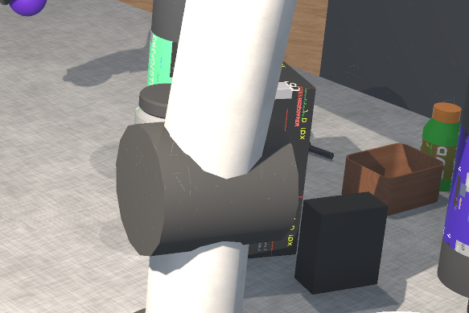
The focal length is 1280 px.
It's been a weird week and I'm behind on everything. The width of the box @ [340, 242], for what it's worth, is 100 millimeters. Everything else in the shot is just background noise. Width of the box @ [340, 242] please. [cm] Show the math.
Actual size ≈ 10.0 cm, as given
No estimate is needed, so the answer is 10.0 cm.
